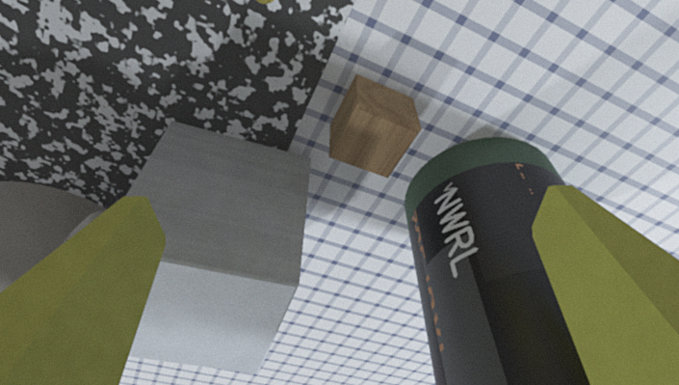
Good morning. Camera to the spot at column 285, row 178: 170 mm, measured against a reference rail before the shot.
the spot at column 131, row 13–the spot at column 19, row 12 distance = 40 mm.
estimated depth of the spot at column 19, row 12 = 143 mm.
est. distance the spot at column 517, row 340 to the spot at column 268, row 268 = 80 mm.
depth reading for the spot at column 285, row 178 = 170 mm.
